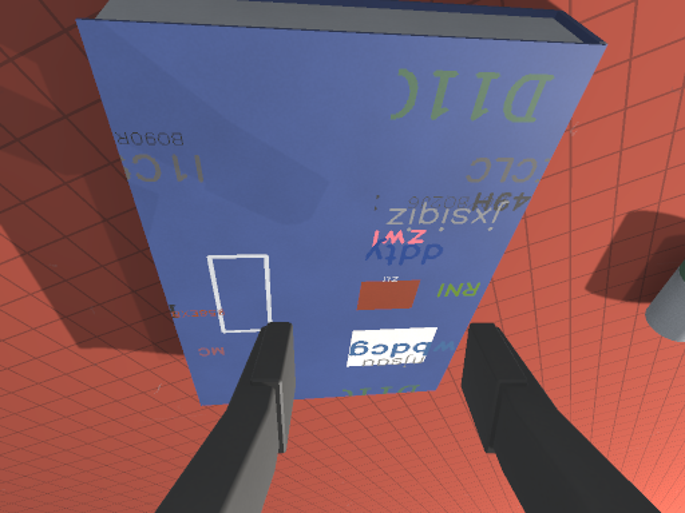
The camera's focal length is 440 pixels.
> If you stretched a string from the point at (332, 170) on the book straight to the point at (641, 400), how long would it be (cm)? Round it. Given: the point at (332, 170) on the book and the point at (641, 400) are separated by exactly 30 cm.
30
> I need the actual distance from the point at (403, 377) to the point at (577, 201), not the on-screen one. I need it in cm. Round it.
10
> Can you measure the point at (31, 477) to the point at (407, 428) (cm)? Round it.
24
